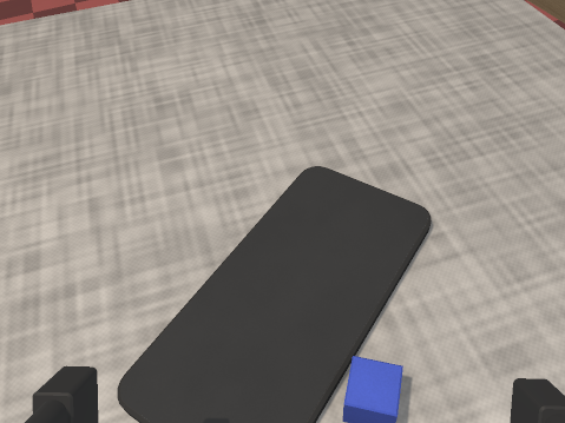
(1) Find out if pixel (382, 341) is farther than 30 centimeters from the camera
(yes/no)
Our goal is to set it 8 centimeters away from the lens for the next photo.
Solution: no
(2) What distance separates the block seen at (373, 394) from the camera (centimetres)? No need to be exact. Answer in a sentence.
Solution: The camera is 19 centimeters from the block seen at (373, 394).
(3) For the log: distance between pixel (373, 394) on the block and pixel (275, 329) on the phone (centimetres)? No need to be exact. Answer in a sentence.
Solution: That's roughly 5 centimeters.
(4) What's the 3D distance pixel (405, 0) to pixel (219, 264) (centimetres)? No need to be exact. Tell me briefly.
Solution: Approximately 30 centimeters.
